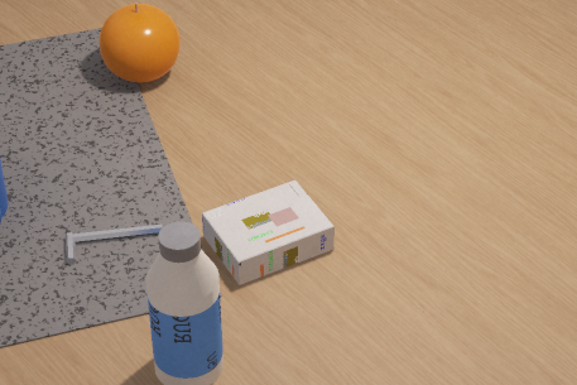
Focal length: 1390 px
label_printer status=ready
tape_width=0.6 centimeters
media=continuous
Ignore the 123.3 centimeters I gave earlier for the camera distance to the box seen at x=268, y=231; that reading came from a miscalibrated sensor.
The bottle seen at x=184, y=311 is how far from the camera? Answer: 102 centimeters
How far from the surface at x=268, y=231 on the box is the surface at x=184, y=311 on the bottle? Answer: 17.2 centimeters
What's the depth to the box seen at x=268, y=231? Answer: 117.3 centimeters
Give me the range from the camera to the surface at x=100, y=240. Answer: 120.4 centimeters
